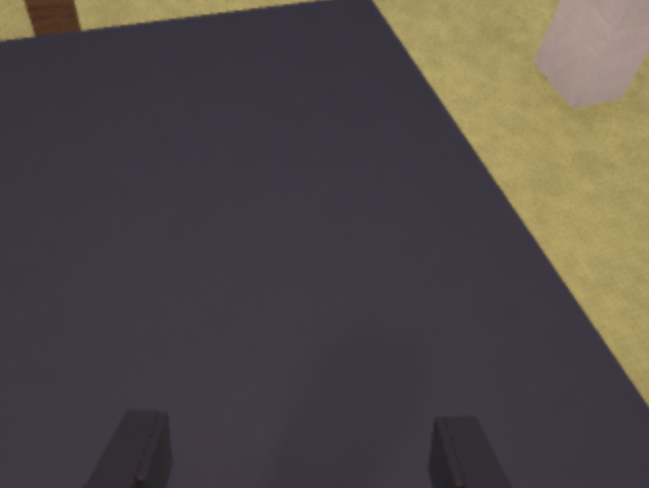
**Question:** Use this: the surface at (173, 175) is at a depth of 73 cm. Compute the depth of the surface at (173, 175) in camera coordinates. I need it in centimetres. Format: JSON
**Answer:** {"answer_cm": 73}

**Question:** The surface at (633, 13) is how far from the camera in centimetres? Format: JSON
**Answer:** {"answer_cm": 192}

